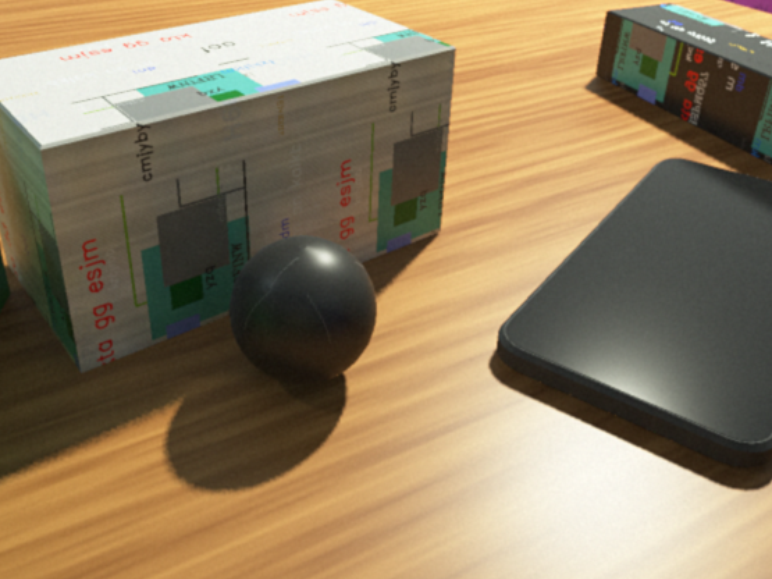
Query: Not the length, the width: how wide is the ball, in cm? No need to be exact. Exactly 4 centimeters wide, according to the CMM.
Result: 4
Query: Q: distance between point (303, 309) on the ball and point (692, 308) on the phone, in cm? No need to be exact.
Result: 13
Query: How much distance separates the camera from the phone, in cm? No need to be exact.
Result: 26
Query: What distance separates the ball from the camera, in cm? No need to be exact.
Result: 22
